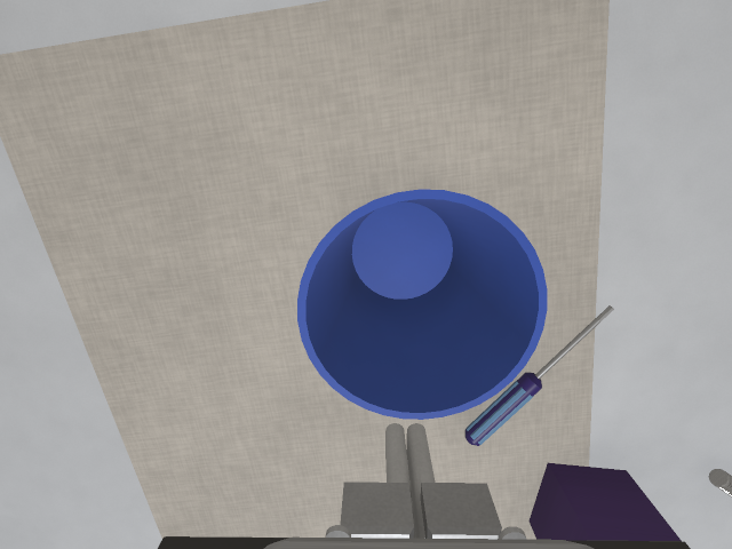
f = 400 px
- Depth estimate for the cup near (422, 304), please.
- 8.7in
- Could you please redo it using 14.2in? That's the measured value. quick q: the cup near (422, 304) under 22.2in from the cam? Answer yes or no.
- yes
